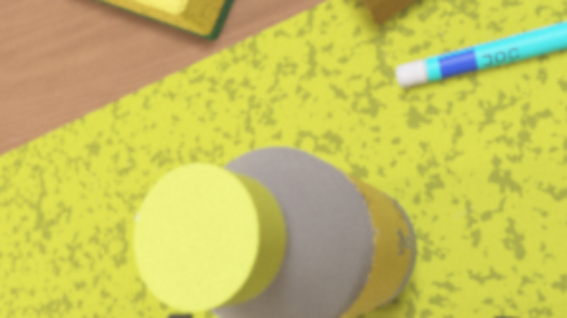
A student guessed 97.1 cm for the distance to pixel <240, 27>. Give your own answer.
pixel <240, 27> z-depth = 24.6 cm
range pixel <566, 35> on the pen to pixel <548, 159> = 4.4 cm
